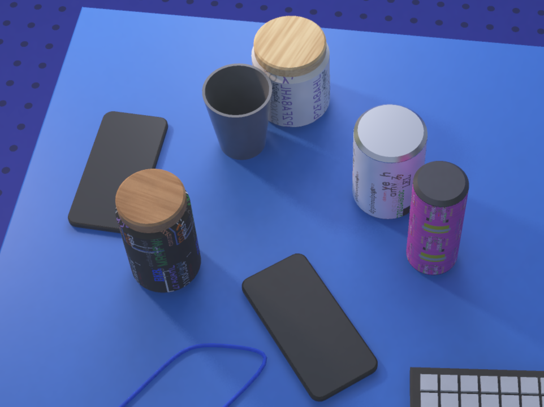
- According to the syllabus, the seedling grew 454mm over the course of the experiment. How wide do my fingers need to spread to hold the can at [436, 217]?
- 52mm
